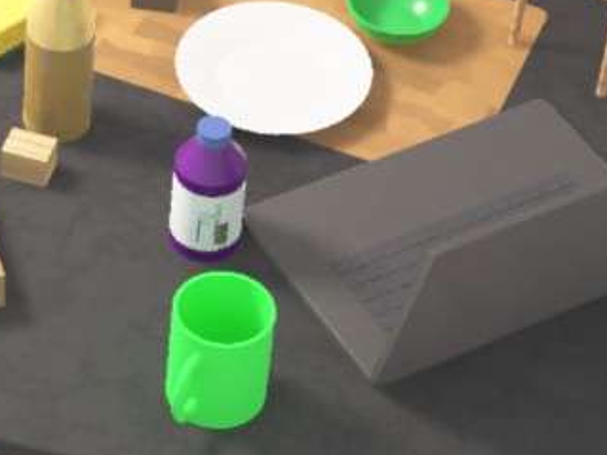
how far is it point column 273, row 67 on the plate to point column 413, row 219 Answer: 0.24m.
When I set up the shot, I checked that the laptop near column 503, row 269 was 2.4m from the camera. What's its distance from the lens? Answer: 2.4m.
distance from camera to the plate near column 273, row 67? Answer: 2.75m.
